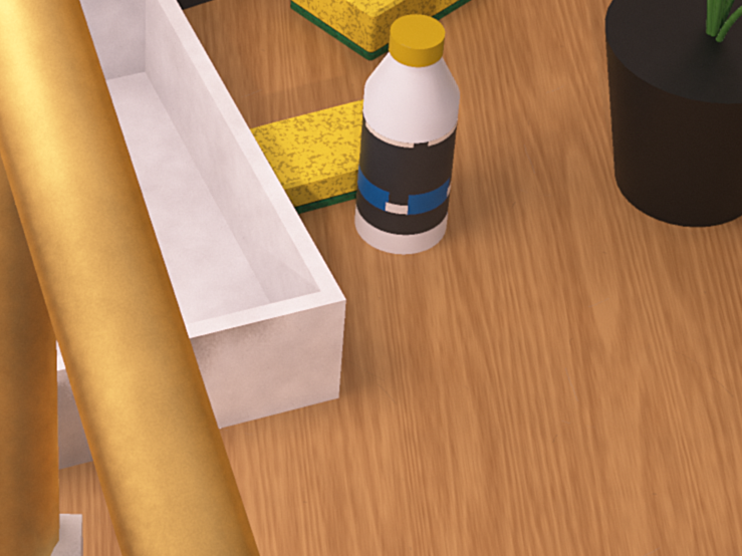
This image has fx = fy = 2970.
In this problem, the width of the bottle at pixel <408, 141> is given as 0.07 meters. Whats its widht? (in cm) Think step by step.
Physical size ≈ 7.0 cm (as stated)
No estimate is needed, so the answer is 7.0 cm.
